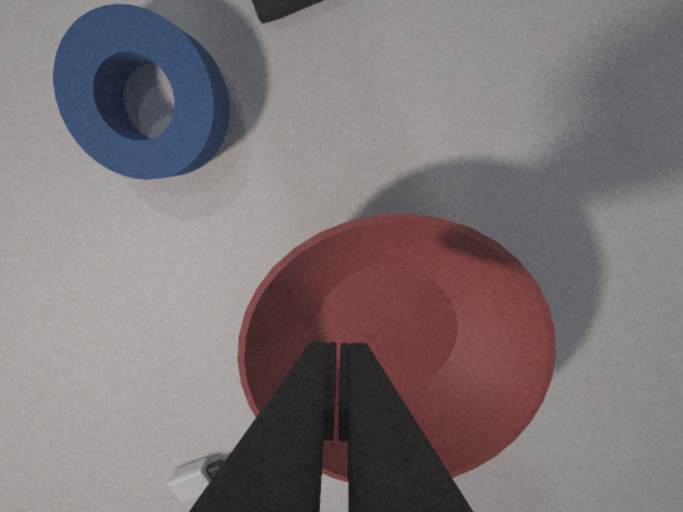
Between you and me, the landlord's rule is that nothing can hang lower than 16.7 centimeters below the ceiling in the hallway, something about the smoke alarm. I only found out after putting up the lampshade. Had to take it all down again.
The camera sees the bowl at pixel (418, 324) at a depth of 17.8 centimeters.
